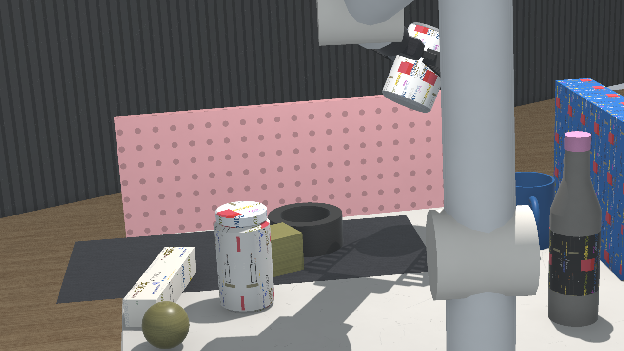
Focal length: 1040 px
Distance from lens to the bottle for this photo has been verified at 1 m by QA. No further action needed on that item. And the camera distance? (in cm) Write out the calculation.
Distance = 100.0 cm (your figure)
Answer: 100.0 cm
